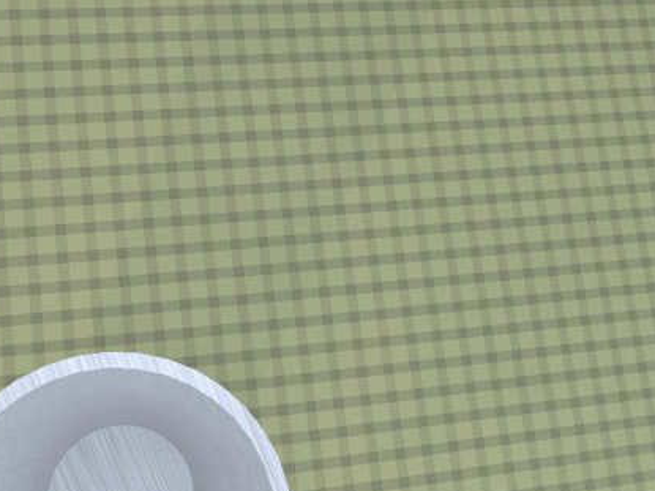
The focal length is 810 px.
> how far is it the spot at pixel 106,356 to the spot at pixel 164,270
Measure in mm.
97mm.
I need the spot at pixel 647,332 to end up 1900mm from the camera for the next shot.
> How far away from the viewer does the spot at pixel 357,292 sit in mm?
258mm.
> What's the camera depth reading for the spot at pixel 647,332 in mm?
278mm.
